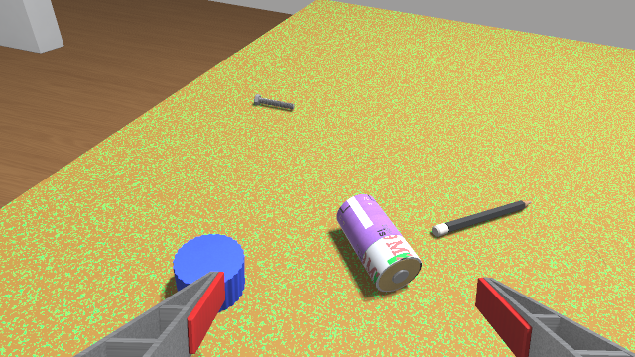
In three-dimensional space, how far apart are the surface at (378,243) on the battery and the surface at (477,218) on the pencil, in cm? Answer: 9.3
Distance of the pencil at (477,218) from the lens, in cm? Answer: 23
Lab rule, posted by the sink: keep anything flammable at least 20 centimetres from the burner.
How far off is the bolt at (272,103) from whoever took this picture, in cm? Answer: 34.2
